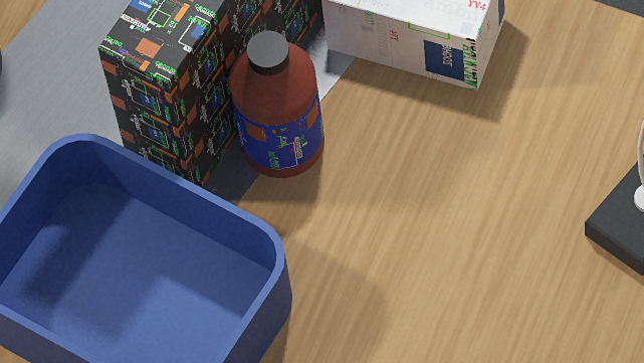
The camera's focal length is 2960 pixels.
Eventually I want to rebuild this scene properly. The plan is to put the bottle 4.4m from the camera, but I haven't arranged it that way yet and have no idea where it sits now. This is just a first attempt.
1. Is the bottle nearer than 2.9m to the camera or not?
yes
